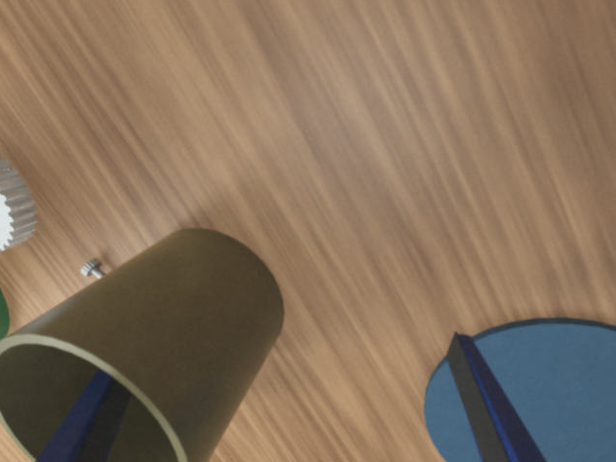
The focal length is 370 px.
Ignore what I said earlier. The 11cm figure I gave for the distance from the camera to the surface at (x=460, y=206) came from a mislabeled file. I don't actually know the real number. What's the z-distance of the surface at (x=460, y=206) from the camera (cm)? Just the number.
13.2

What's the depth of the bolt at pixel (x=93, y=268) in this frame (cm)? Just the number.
18.9

